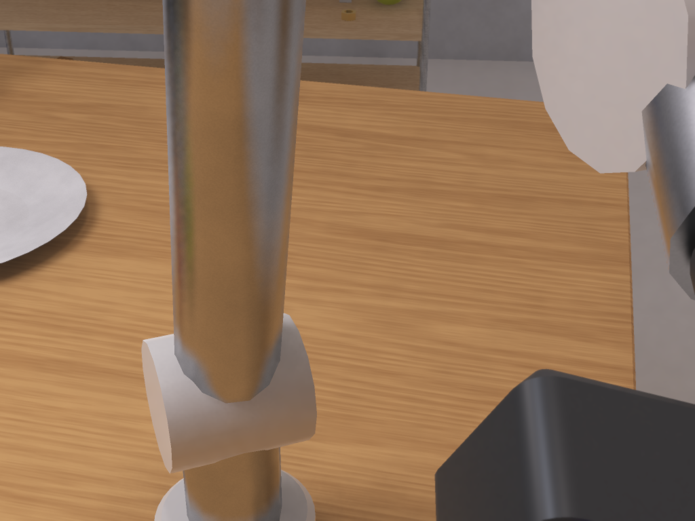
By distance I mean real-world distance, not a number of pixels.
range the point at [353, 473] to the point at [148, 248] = 0.308 metres
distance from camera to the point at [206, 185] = 0.385 metres
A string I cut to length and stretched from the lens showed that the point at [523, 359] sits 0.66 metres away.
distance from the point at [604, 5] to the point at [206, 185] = 0.172 metres
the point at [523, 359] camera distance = 0.66 metres
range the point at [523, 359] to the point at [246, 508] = 0.251 metres
